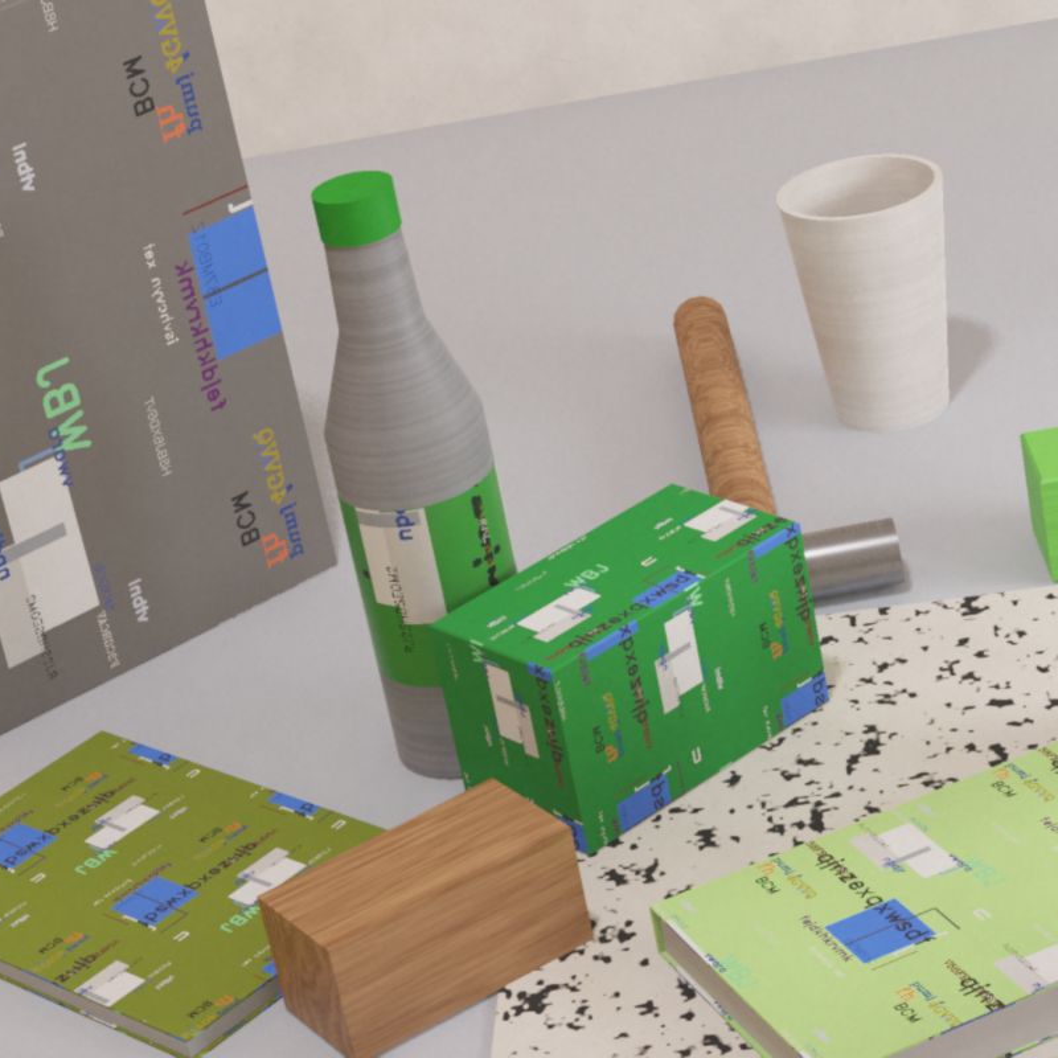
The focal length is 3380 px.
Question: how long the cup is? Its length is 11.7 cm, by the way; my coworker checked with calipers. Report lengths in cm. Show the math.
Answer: Real size = 11.7 cm (from the question)
Answer: 11.7 cm
